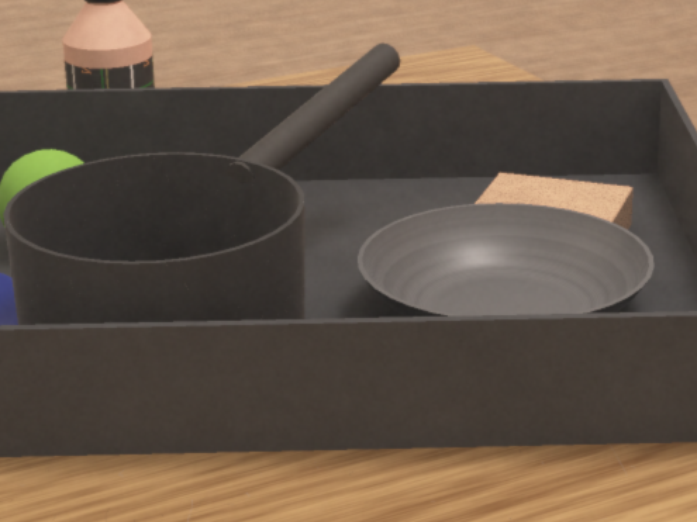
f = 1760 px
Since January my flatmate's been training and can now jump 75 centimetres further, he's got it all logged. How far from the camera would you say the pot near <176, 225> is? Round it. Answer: 109 centimetres.
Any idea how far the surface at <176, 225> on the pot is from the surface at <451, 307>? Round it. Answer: 18 centimetres.
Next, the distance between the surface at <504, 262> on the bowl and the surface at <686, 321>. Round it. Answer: 24 centimetres.
